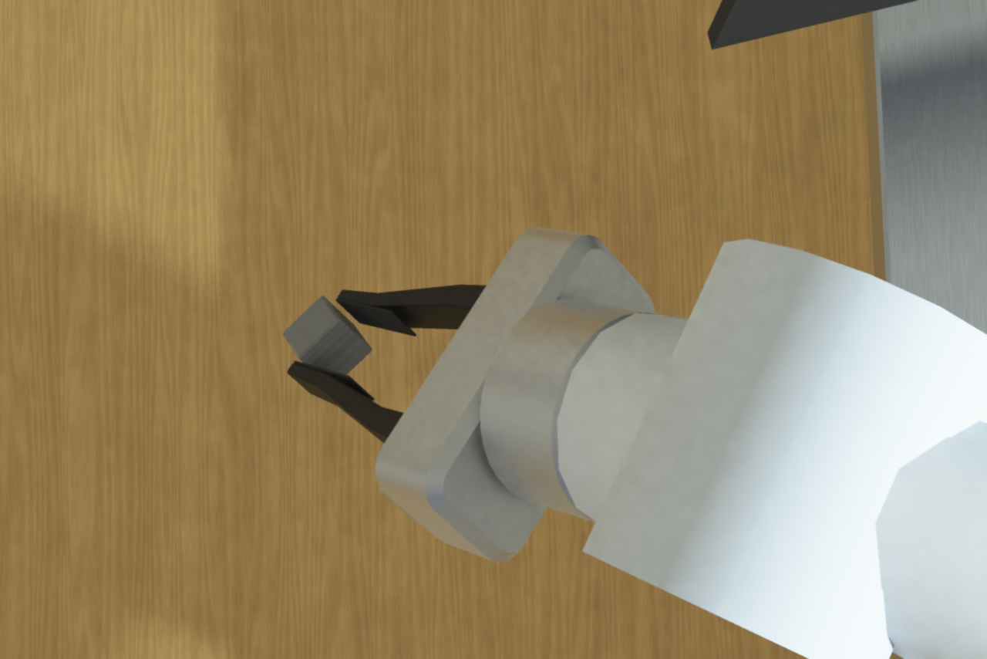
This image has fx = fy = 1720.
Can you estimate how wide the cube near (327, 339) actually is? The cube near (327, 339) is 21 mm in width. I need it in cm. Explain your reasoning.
Actual size = 2.1 cm (your figure)
There's nothing to calculate: the width is 2.1 cm.
